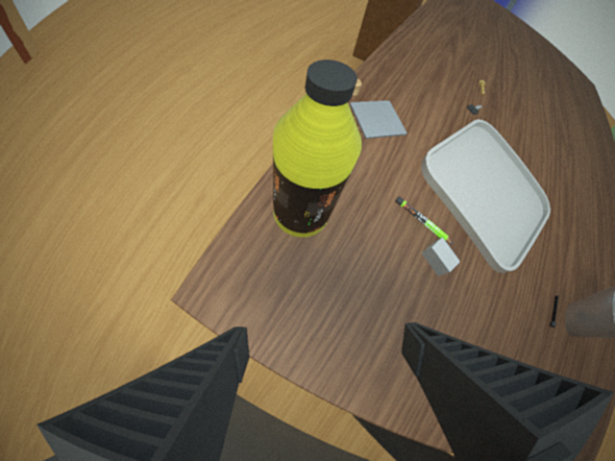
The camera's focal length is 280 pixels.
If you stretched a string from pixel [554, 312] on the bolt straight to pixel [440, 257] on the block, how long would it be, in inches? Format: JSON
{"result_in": 10.4}

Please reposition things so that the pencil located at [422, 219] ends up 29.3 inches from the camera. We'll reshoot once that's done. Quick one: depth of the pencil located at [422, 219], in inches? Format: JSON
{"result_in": 13.6}

